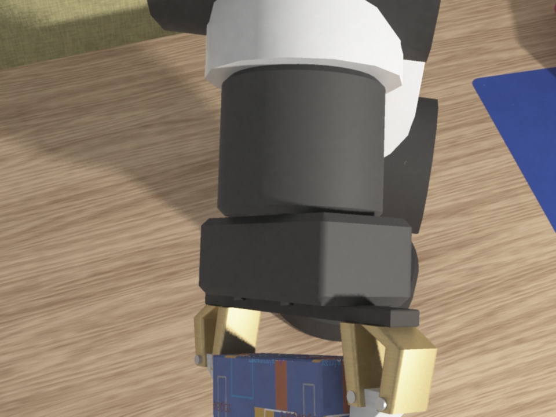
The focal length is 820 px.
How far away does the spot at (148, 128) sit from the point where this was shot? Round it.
The camera is 35 inches from the spot at (148, 128).
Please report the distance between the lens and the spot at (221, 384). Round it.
Maybe 14 inches.
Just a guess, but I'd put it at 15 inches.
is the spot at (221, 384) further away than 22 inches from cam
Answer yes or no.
no
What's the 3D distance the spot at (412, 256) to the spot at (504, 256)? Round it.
Roughly 4 inches in a straight line.
